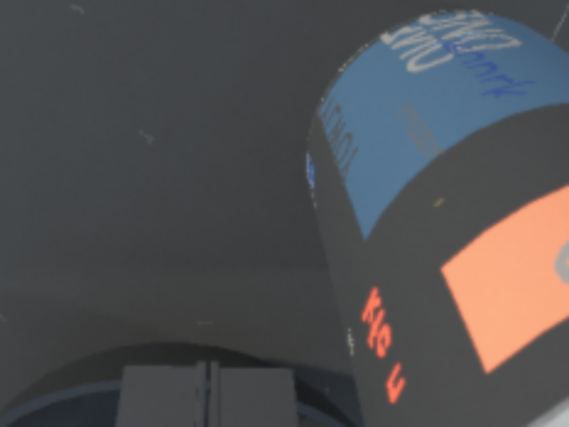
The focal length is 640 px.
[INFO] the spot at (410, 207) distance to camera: 4 inches
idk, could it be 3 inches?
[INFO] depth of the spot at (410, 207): 4 inches
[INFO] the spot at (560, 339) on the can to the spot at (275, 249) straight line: 5 inches
